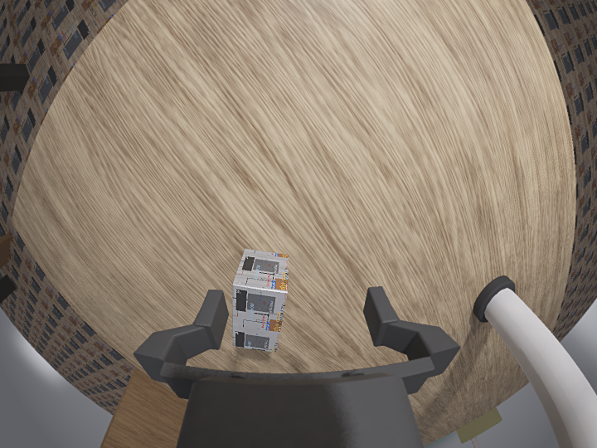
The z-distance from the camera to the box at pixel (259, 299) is 20.5 centimeters.
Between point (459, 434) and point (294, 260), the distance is 158.4 centimeters.
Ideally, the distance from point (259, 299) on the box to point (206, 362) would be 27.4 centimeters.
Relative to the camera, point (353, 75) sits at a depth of 19.4 centimeters.
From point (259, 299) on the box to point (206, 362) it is 25 centimeters.
